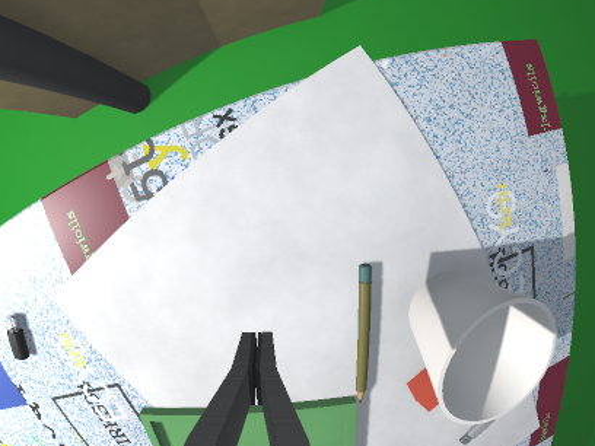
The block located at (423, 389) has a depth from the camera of 9 inches.
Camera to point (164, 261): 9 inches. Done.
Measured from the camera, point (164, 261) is 9 inches away.
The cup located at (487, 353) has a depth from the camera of 9 inches.
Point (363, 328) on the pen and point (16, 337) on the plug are 12 inches apart.
